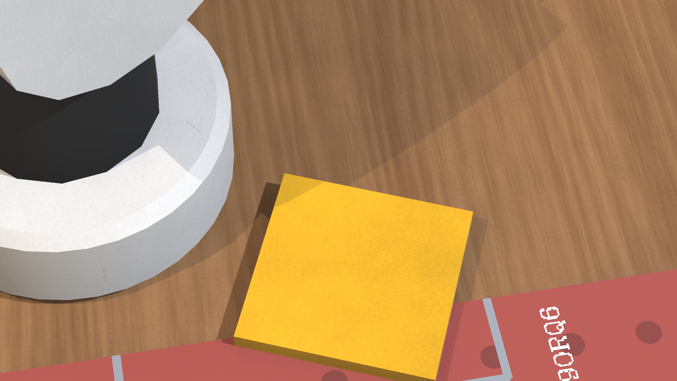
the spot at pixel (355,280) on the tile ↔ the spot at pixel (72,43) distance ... 129 millimeters
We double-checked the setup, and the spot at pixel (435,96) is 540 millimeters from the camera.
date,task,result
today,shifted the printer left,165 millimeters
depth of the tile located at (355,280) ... 489 millimeters
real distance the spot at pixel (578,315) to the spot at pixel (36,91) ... 182 millimeters
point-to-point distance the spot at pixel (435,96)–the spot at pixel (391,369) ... 109 millimeters
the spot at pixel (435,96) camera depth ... 540 millimeters
